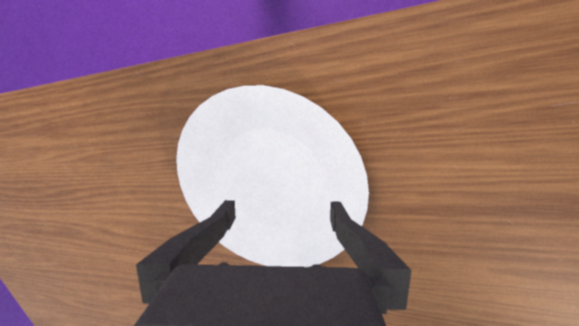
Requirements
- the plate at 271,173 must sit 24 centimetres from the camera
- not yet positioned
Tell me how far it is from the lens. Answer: I'd say 28.1 centimetres.
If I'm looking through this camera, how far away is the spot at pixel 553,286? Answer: It's 24.5 centimetres away.
